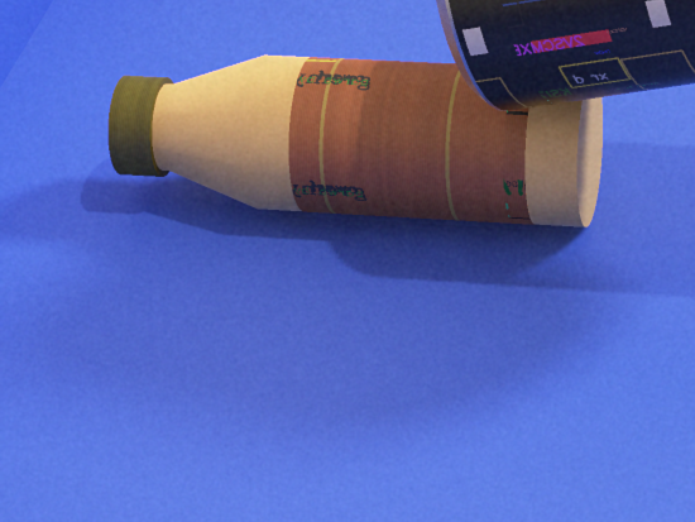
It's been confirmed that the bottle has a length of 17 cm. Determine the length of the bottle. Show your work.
Real size = 17.0 cm (your figure)
So the length is 17.0 cm.
